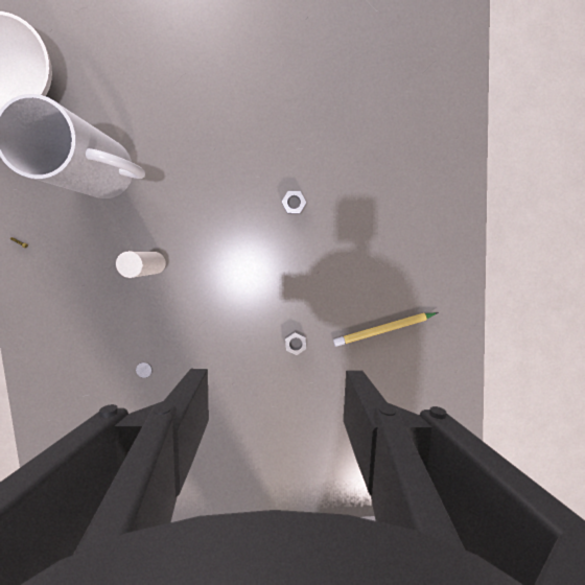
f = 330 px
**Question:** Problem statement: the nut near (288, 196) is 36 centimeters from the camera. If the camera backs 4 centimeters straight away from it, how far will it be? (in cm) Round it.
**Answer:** 40 centimeters

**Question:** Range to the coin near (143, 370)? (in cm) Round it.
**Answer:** 39 centimeters

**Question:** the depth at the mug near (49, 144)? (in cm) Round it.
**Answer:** 32 centimeters

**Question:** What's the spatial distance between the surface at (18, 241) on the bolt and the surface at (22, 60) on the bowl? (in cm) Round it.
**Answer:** 19 centimeters

